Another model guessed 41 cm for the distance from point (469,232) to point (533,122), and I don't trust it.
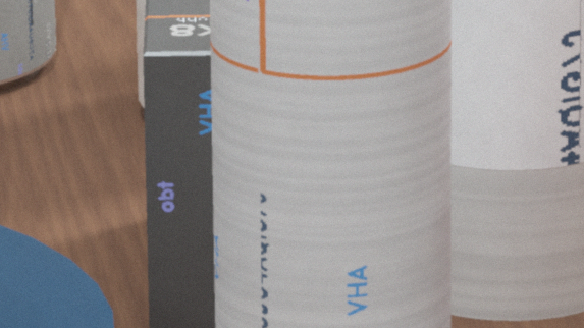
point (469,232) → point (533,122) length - 3.3 cm
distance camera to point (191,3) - 112.2 cm
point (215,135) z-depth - 99.7 cm
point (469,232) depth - 111.9 cm
